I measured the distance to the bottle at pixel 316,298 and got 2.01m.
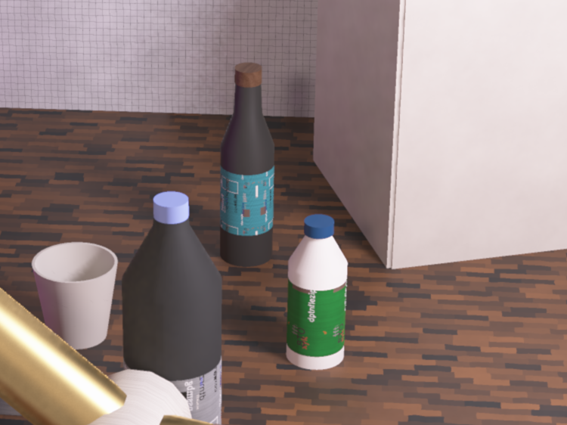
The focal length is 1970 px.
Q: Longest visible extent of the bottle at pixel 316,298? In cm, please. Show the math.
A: Depth = 201.0 cm, as given
Edges: (314, 369), (319, 214)
Size in pixels = sqrt((319 - 314)^2 + (369 - 214)^2) = 155 px
Actual size = depth * size in pixels / focal length = 201.0 * 155 / 1970 = 15.8 cm
